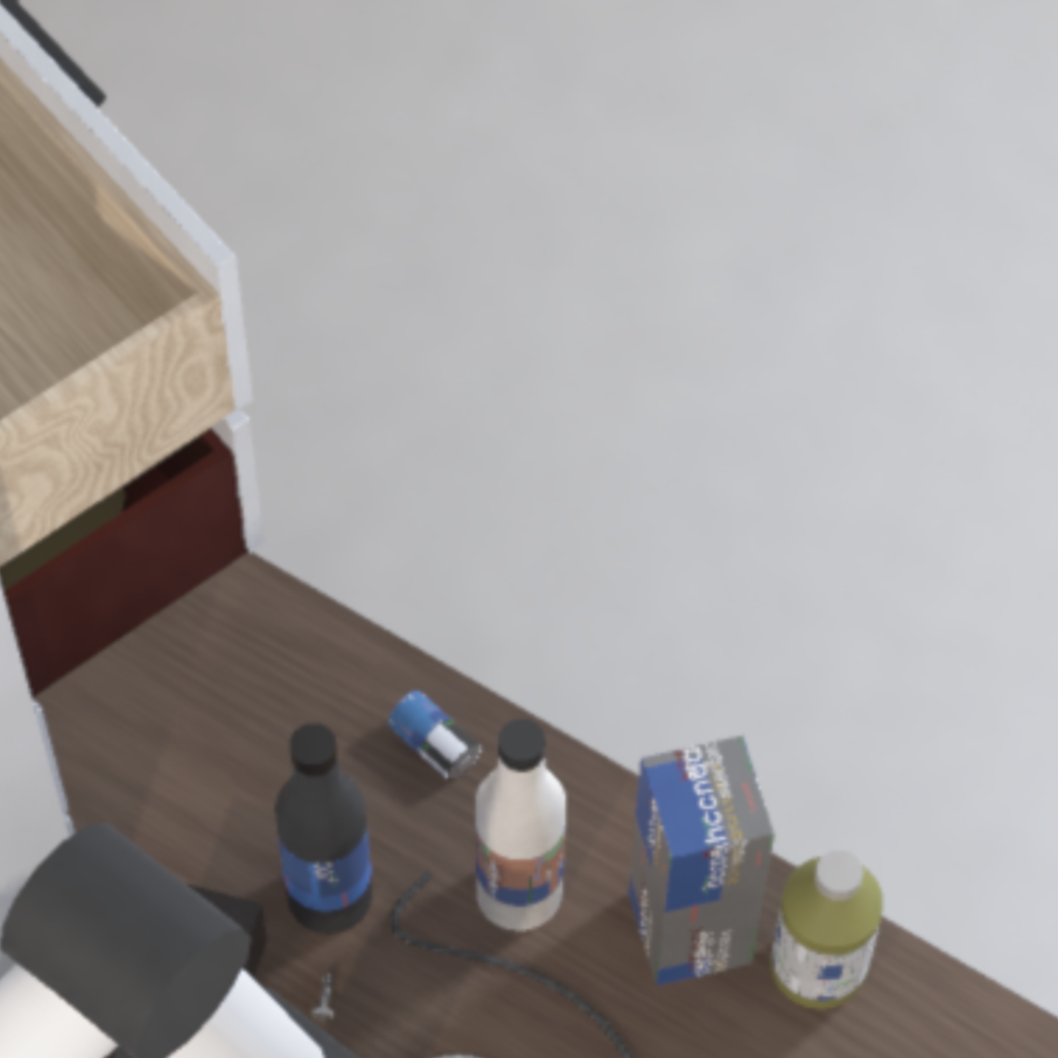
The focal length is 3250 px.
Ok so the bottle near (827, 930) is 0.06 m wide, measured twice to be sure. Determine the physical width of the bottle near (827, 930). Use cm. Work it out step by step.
Actual span ~ 6.0 cm (given)
No estimate is needed, so the answer is 6.0 cm.
